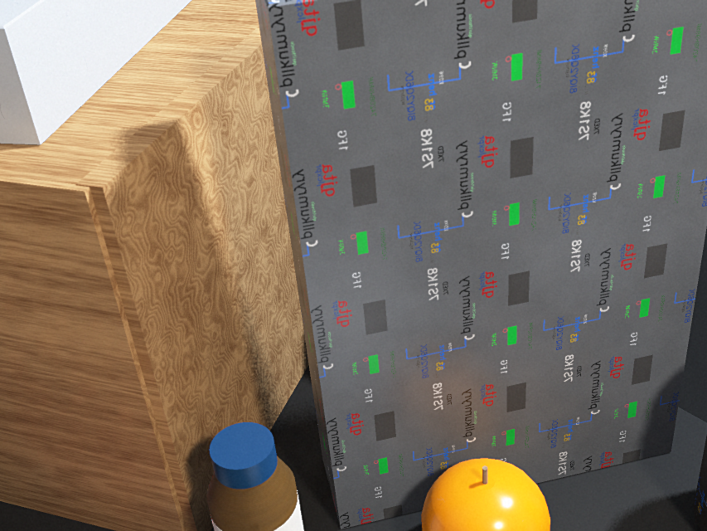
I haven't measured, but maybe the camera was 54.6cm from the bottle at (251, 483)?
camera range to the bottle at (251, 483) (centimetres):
42.4
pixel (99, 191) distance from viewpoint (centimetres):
37.8
